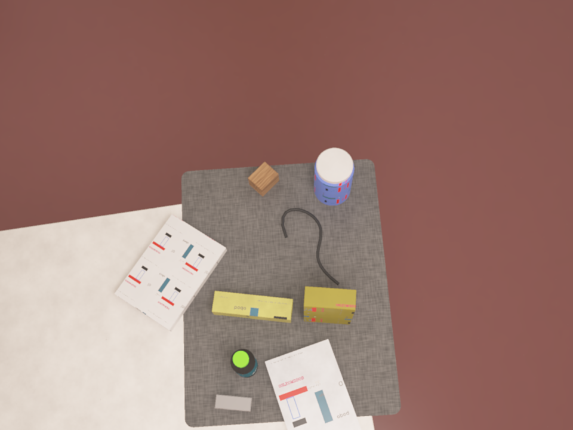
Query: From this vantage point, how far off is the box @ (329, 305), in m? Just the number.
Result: 1.28
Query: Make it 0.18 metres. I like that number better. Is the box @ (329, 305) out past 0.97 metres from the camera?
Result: yes
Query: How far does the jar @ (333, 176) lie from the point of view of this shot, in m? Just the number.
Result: 1.39
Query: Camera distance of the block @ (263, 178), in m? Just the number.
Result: 1.51
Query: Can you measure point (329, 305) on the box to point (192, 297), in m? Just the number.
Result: 0.33
